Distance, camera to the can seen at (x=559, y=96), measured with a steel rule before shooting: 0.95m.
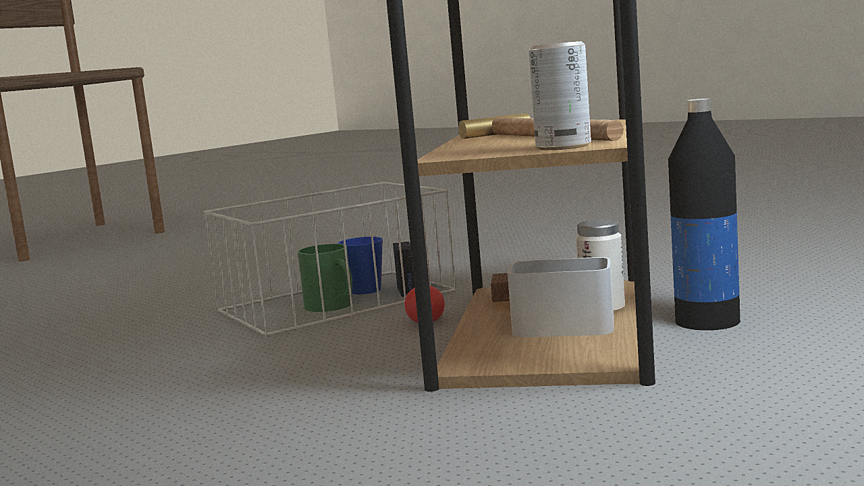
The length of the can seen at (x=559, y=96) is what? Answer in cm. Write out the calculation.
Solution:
Distance: about 95.0 cm (your figure)
Edges: (556, 43), (564, 149)
Apparent span = sqrt((564 - 556)^2 + (149 - 43)^2) = 106 px
Focal length: about 930 px
Physical span = distance * apparent span / focal length = 95.0 * 106 / 930 = 10.8 cm
